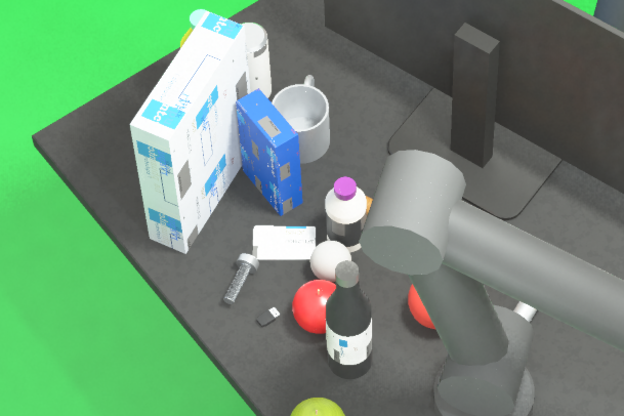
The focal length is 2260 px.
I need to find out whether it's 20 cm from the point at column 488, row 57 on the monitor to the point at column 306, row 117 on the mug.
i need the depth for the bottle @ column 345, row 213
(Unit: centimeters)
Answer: approx. 304 cm
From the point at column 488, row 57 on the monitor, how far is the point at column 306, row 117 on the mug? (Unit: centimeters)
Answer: approx. 38 cm
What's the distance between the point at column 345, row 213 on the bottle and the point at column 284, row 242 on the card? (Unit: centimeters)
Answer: approx. 13 cm
